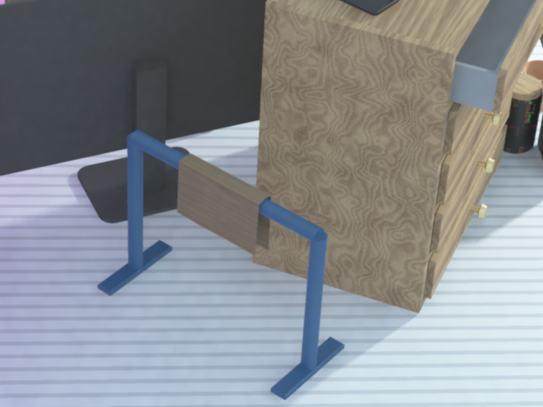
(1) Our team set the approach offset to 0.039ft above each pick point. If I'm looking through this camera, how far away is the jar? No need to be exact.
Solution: About 11ft
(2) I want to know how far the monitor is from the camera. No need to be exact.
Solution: About 10ft
